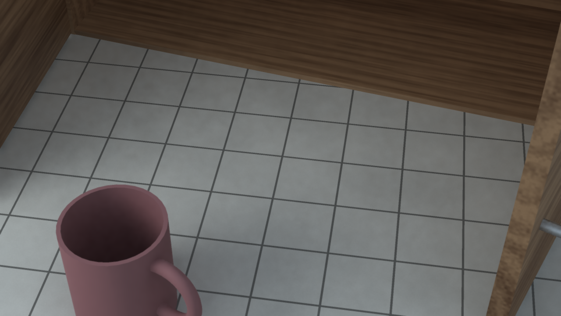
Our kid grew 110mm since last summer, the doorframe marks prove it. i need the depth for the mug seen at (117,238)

Around 654mm.

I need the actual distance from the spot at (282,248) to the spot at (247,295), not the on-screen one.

About 52mm apart.

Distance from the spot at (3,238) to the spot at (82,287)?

About 135mm.

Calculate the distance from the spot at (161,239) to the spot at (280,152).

Straight line: 207mm.

